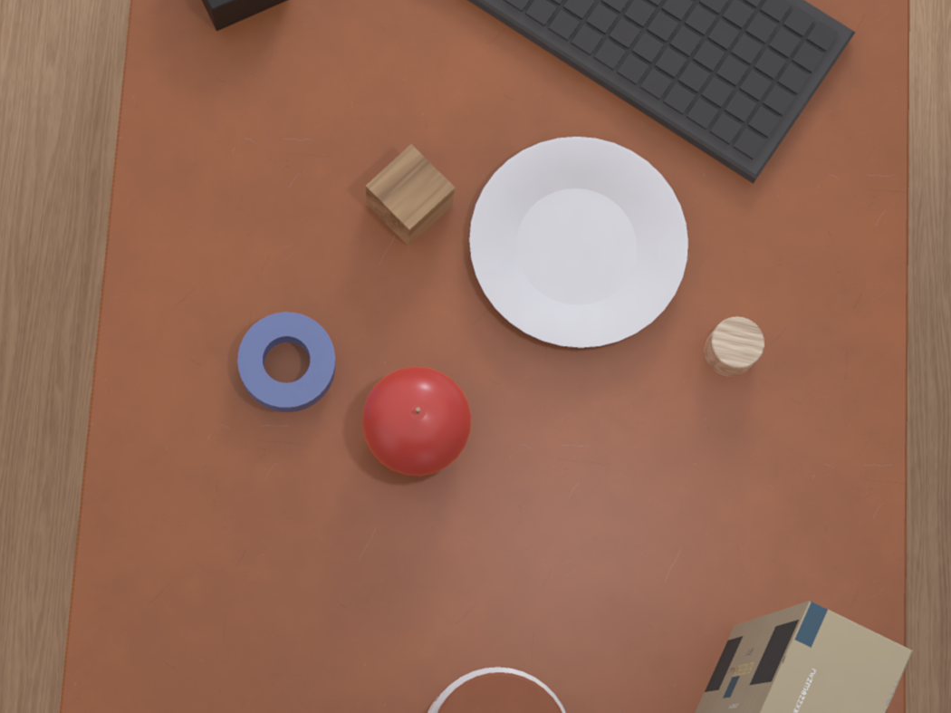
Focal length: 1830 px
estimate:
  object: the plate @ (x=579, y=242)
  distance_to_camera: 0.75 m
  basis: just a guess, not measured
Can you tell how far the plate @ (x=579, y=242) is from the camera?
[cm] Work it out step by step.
True size ≈ 14.7 cm
Edges: (502, 165), (655, 318)
Size in pixels = √((655 − 502)² + (318 − 165)²) = 216 px
Depth = focal length × true size / size in pixels = 1830 × 14.7 / 216 = 124.5 cm
